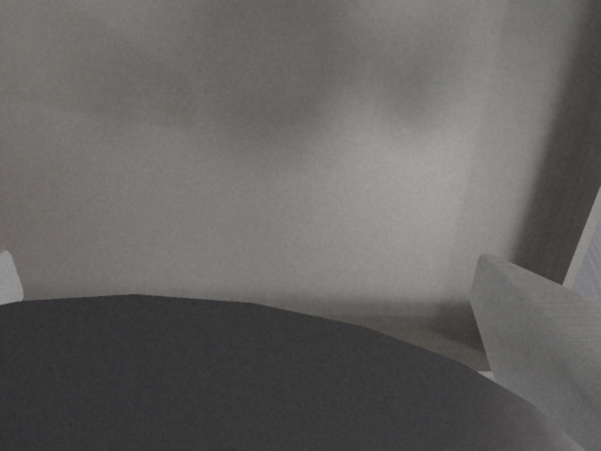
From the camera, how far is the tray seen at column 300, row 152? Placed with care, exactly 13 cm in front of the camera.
13 cm

